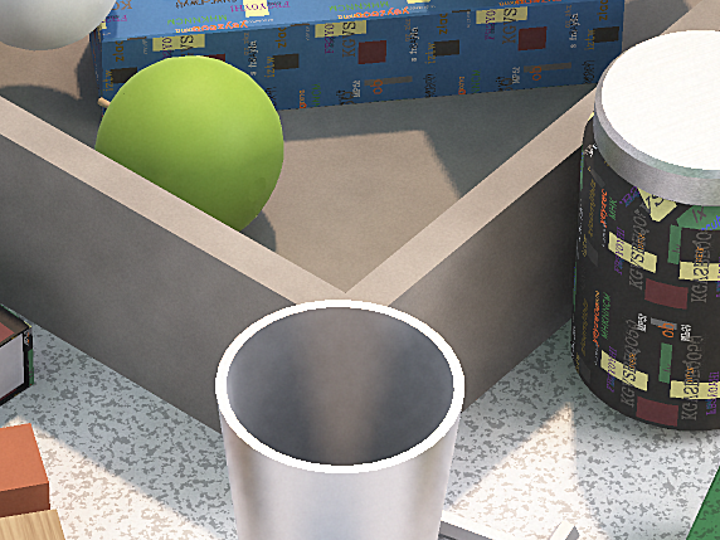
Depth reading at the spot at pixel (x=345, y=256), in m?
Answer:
Around 1.65 m
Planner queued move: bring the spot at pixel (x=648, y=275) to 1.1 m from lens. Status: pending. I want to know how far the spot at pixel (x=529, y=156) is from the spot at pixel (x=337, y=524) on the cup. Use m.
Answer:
Around 0.18 m
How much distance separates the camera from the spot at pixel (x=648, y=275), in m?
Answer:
Around 1.55 m
